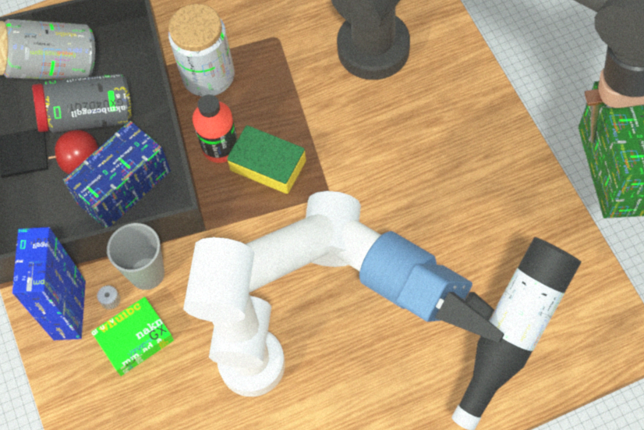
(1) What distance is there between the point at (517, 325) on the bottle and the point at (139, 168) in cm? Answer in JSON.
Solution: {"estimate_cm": 59.9}
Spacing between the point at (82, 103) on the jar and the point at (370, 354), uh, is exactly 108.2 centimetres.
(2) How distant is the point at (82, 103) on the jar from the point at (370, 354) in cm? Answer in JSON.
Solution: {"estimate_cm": 108.2}
